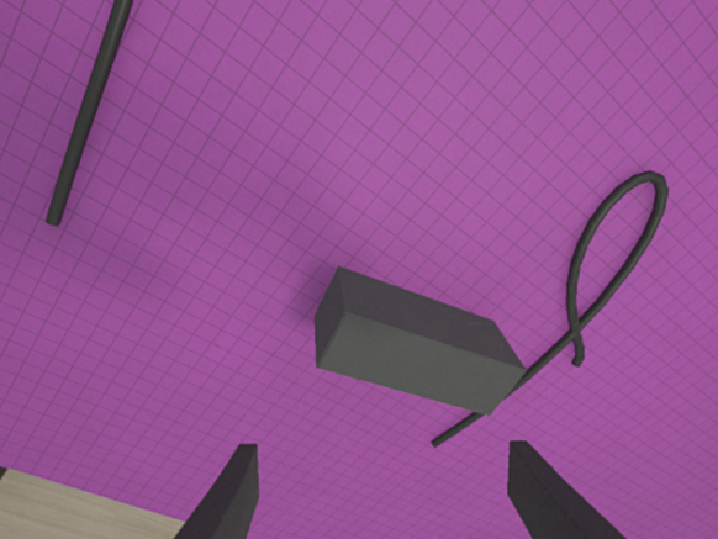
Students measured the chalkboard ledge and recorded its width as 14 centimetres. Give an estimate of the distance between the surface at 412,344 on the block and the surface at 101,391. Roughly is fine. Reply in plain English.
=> The straight-line distance between the surface at 412,344 on the block and the surface at 101,391 is 20 centimetres.
